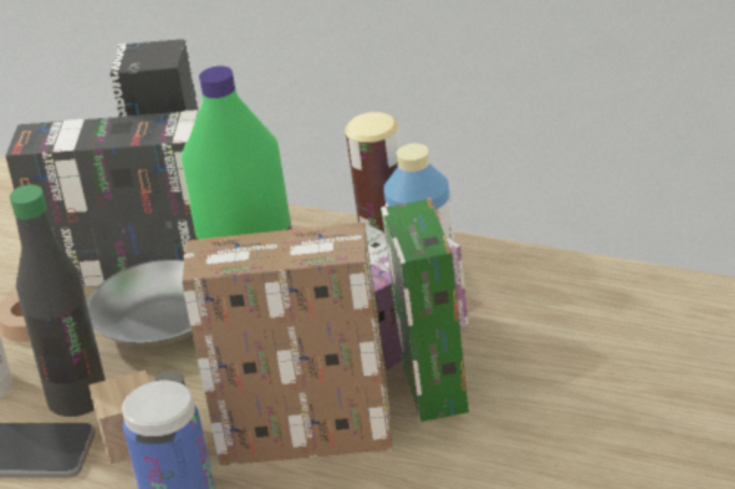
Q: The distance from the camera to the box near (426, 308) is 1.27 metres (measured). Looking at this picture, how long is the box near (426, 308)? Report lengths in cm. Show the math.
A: Distance = 127.0 cm (given)
Endpoints: (413, 202), (440, 417)
Apparent size = sqrt((440 - 413)^2 + (417 - 202)^2) = 217 px
Focal length ≈ 1960 px
Actual size = distance * apparent size / focal length = 127.0 * 217 / 1960 = 14.1 cm
